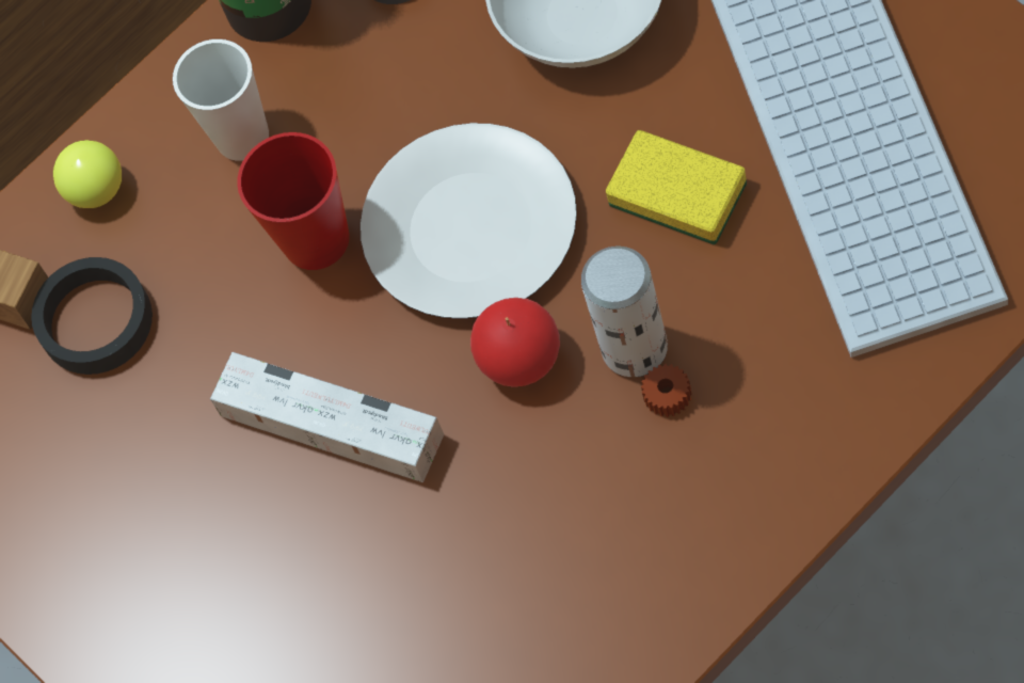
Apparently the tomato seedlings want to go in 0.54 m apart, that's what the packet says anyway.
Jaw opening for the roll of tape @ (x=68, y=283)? Roughly 0.09 m.
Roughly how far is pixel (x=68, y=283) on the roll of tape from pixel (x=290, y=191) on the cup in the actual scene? About 0.2 m apart.
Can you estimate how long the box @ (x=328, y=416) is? It's about 0.19 m long.
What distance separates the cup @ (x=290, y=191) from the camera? The camera is 2.37 m from the cup @ (x=290, y=191).
